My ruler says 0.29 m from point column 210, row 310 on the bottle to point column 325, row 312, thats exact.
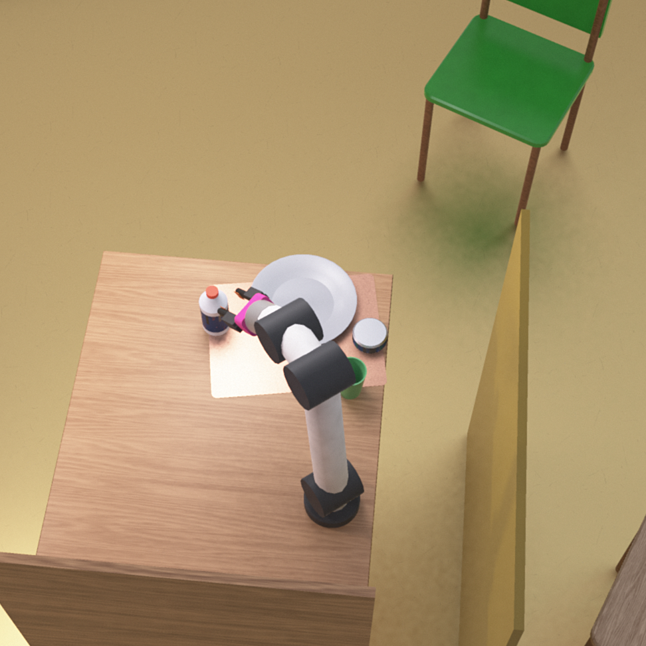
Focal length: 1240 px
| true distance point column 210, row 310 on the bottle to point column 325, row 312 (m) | 0.29 |
